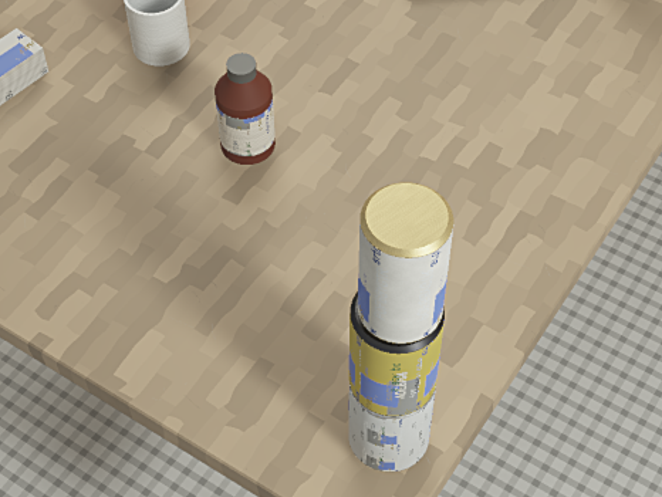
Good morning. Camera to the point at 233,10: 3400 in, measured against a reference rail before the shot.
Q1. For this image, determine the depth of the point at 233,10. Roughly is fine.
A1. I think there's been a mix-up: it looks like 59 in, not 3400 in.

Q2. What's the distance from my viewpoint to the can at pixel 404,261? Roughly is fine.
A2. 35 in

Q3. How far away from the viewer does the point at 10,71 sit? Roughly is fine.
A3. 55 in

